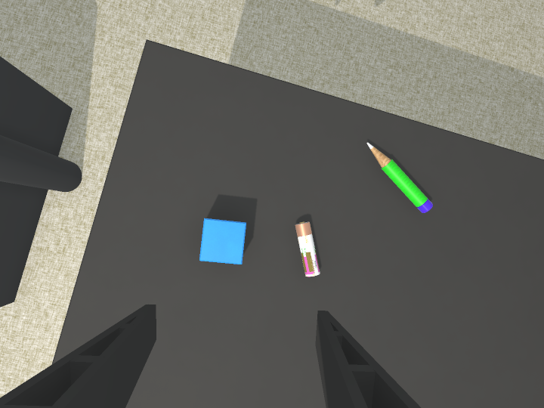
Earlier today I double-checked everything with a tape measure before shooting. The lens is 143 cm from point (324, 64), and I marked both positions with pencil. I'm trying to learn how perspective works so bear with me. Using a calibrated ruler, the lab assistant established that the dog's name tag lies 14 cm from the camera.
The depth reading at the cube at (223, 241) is 50 cm.
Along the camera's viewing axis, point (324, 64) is 143 cm out.
